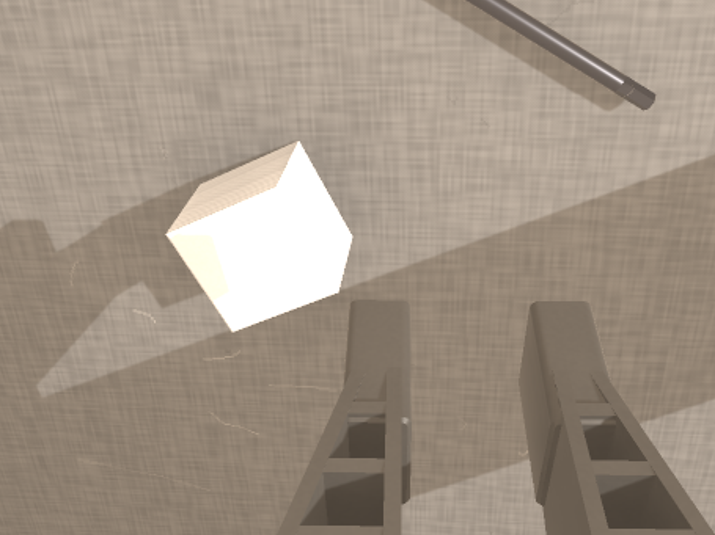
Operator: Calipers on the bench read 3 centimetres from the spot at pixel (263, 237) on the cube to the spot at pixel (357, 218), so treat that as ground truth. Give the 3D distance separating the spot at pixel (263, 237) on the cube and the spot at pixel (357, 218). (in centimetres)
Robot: 3cm
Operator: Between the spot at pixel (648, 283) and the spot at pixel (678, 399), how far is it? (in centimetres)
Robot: ~3.4cm
